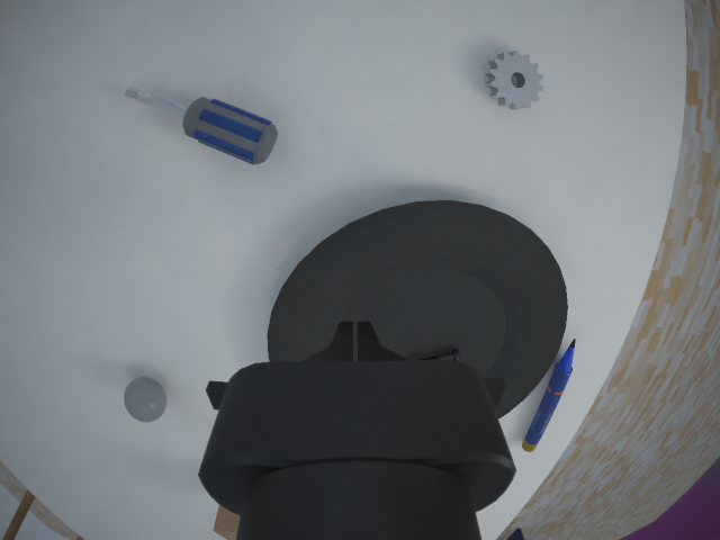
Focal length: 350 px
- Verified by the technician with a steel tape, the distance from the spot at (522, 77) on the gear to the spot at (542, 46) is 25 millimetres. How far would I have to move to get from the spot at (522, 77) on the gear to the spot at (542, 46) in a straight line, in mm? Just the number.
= 25
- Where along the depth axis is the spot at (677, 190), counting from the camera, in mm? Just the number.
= 654
